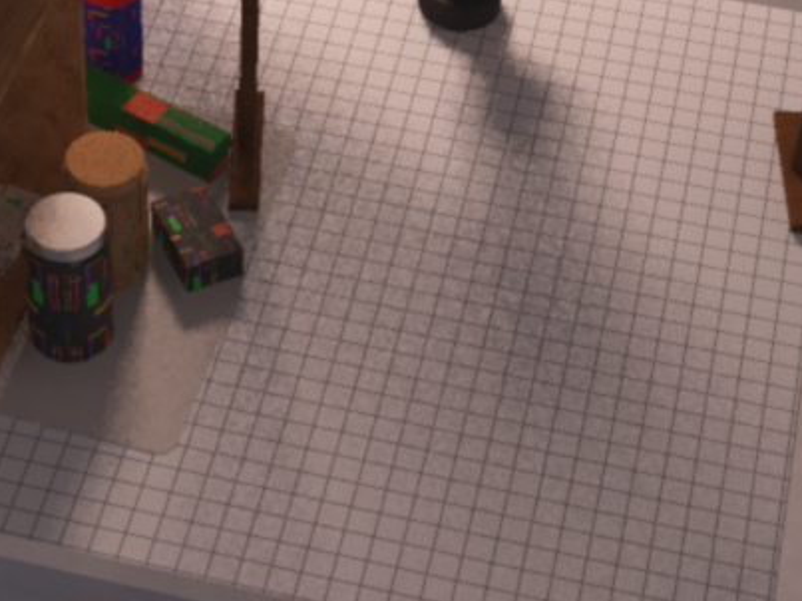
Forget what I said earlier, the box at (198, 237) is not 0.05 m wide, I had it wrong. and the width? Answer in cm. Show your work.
Depth ≈ 232.1 cm
Endpoints: (168, 254), (225, 222)
Size in pixels = sqrt((225 - 168)^2 + (254 - 222)^2) = 65 px
Focal length ≈ 2470 px
Actual size = depth * size in pixels / focal length = 232.1 * 65 / 2470 = 6.1 cm
